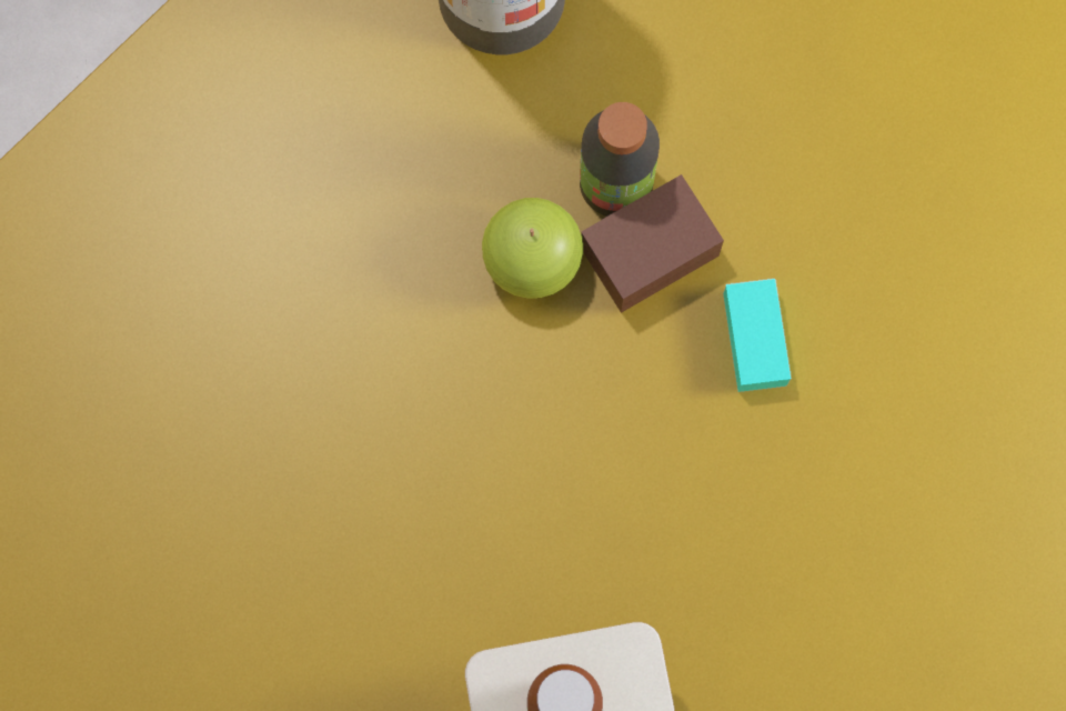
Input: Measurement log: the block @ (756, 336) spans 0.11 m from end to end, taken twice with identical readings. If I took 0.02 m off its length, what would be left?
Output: That comes to 0.09 m.
